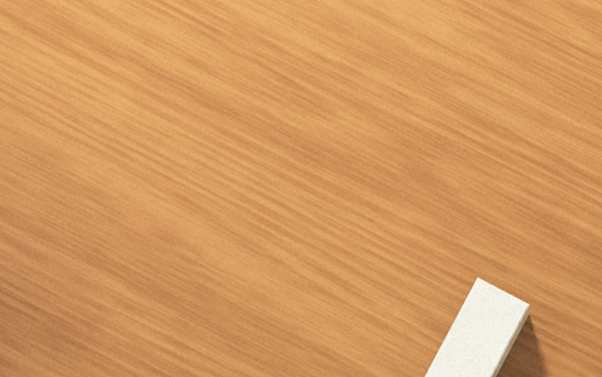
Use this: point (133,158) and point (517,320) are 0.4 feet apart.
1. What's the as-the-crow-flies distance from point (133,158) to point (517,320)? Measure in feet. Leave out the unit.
0.4
